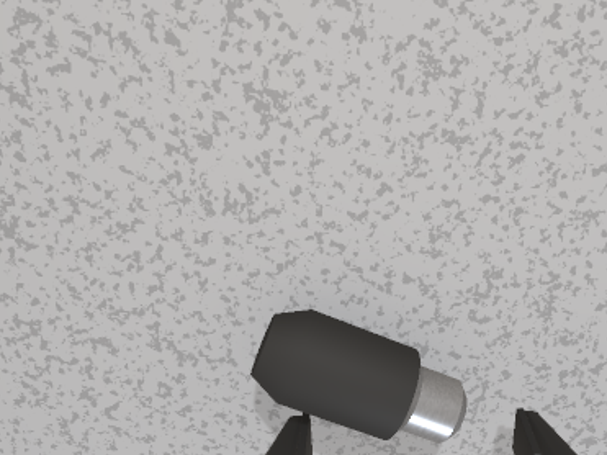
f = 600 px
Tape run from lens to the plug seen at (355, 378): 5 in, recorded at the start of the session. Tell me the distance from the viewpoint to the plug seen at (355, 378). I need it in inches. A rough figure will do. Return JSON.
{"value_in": 5}
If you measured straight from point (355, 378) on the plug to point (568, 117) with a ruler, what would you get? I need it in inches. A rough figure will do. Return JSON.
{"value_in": 3}
